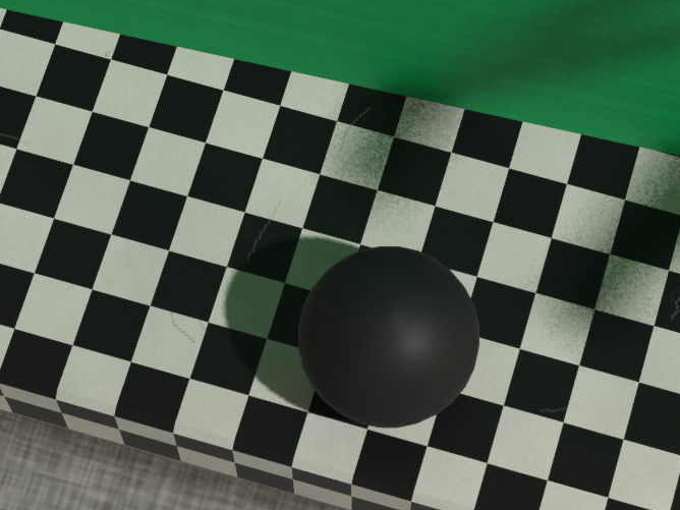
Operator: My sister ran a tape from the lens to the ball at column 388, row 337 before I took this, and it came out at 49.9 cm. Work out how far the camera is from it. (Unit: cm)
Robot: 49.9 cm.
